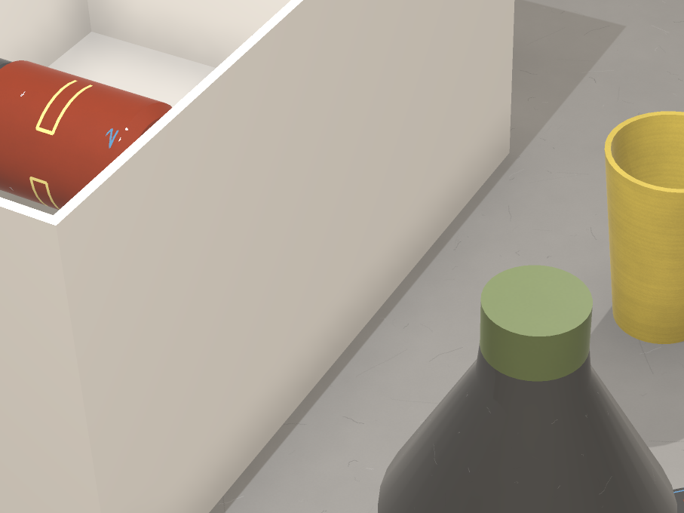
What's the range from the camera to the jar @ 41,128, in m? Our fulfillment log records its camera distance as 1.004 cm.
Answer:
Roughly 1.004 meters. The 1.004 cm figure must have the wrong number or unit.
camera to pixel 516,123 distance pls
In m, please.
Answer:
~1.113 meters
